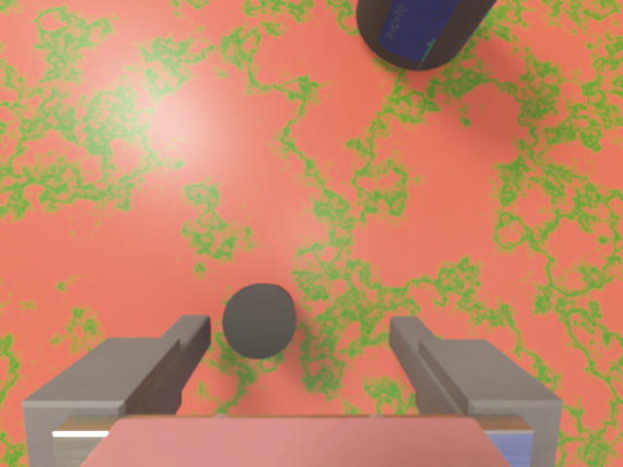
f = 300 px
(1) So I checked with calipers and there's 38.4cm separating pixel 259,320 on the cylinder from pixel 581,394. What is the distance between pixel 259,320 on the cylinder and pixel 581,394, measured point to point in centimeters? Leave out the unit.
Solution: 38.4
